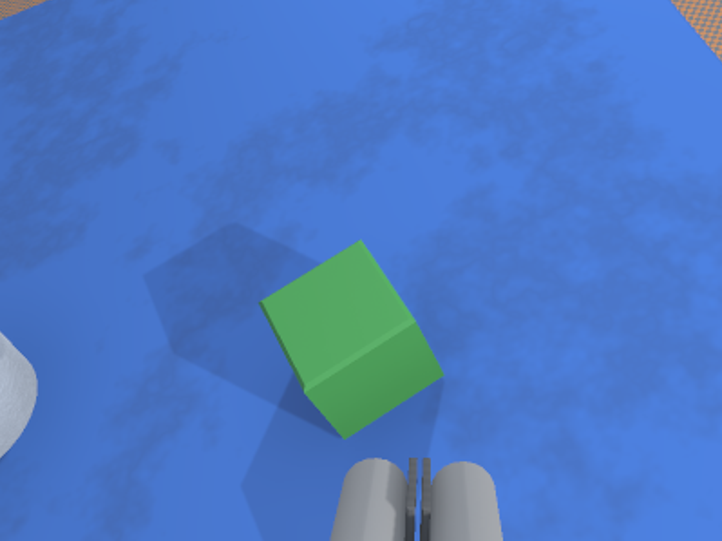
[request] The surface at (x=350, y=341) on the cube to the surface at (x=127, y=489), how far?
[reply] 10.9 centimeters
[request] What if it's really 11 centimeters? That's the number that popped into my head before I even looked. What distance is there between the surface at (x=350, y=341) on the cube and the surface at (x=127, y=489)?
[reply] 10.9 centimeters
